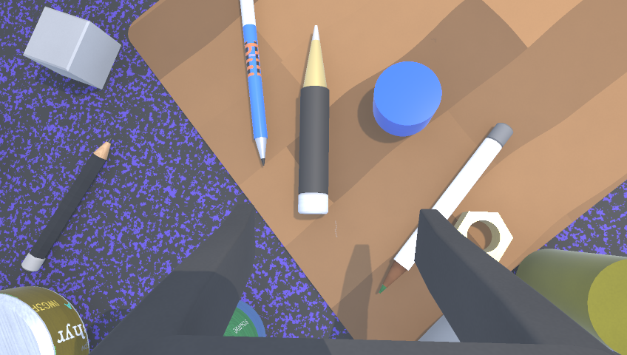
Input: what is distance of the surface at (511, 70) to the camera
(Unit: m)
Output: Close to 0.23 m.
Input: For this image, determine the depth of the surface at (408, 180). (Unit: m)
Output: Approximately 0.229 m.
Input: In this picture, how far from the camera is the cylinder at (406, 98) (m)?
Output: The depth is 0.21 m.
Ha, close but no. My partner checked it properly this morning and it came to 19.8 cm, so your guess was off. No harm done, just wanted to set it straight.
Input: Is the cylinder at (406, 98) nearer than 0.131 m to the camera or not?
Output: no
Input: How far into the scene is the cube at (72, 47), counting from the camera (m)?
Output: That's 0.22 m.
